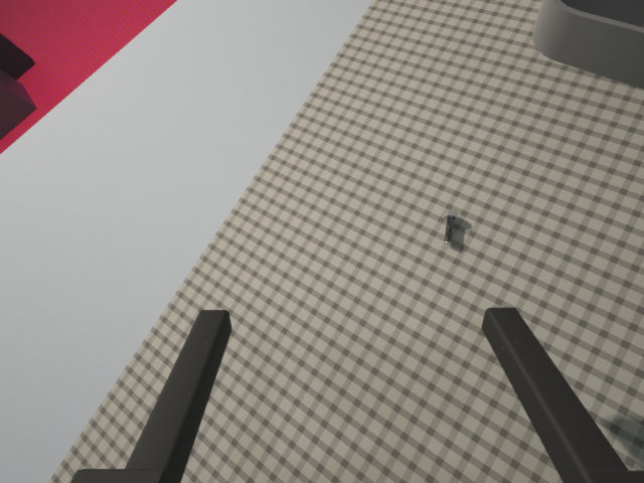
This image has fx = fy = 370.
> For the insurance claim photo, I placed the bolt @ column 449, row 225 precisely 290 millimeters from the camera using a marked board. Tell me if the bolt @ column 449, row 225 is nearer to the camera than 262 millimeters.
no
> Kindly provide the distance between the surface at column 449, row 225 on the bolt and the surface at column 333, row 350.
133 millimeters
